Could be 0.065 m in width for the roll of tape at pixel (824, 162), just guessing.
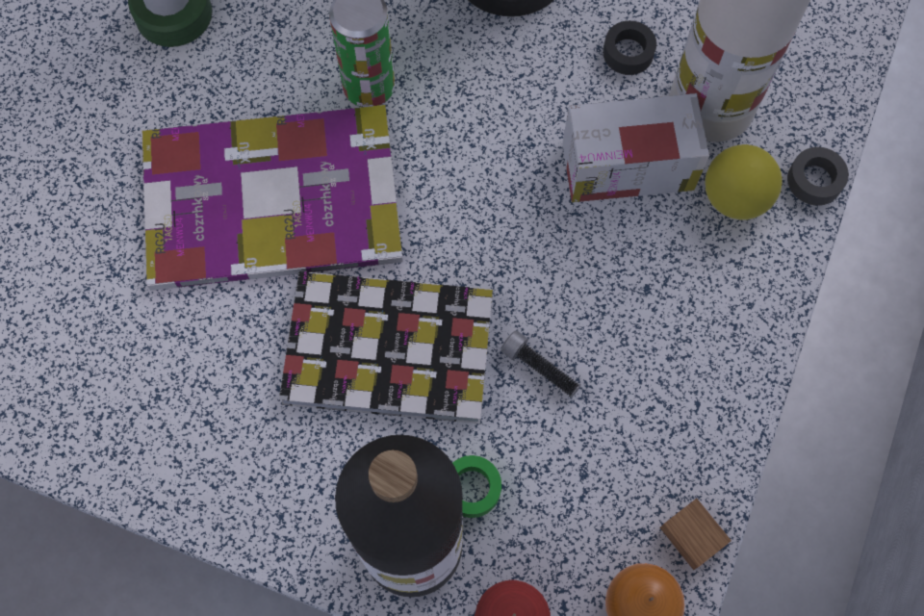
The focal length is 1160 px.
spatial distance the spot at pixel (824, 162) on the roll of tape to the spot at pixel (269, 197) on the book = 0.542 m
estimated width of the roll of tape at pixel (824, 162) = 0.053 m
